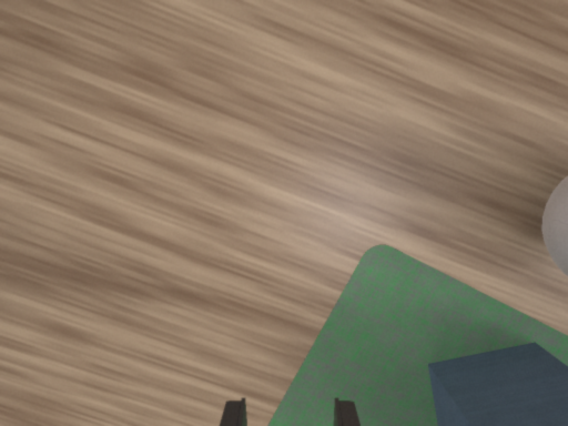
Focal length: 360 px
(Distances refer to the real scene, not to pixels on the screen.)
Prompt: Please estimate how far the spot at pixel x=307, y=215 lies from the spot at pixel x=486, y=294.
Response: 8.9 cm.

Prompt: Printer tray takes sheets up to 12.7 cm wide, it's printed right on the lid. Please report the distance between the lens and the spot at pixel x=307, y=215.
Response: 15.7 cm.

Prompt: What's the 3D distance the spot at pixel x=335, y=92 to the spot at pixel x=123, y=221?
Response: 10.6 cm.

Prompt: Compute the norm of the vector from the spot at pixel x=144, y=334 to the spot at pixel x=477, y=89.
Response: 18.1 cm.

